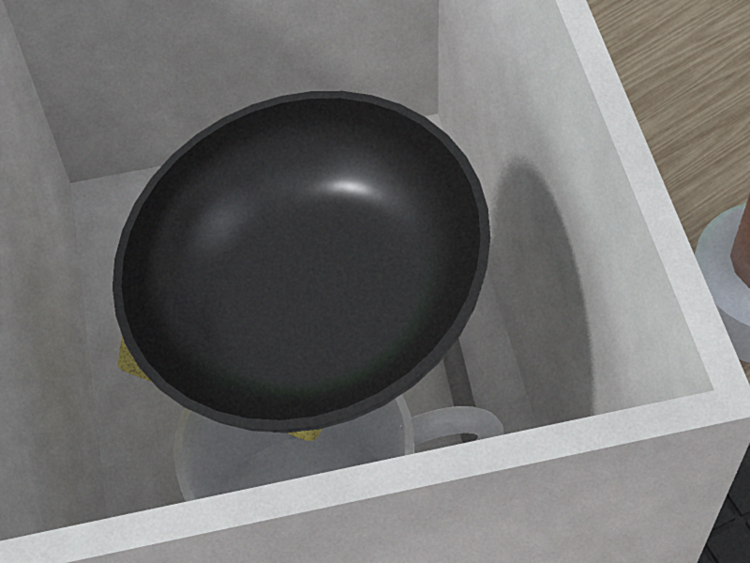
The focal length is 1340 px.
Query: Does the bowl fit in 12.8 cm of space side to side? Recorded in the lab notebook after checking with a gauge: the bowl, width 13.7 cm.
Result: no
